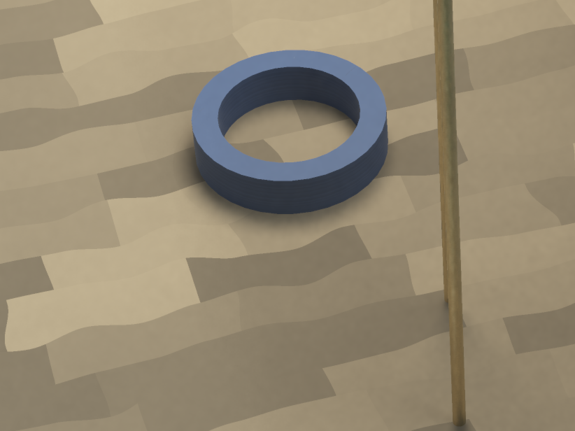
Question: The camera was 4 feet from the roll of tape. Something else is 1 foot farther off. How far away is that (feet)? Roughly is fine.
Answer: 5 feet

